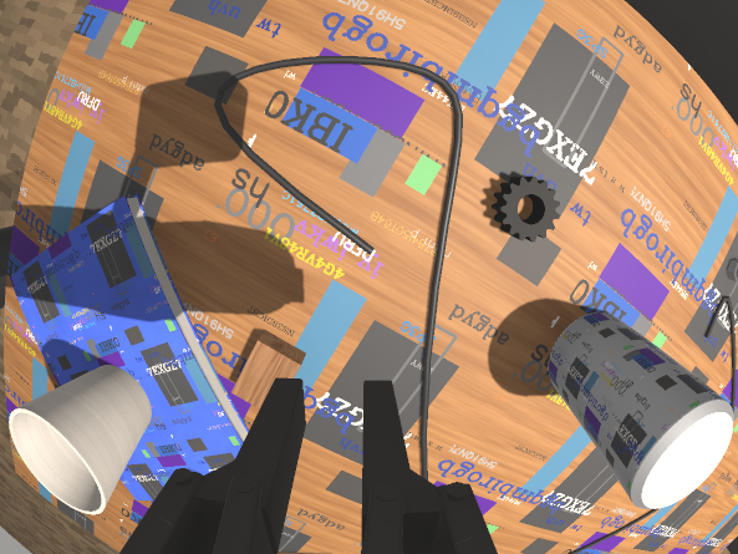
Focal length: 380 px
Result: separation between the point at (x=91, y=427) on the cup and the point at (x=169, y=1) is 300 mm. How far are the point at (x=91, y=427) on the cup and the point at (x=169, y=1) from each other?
300 mm.
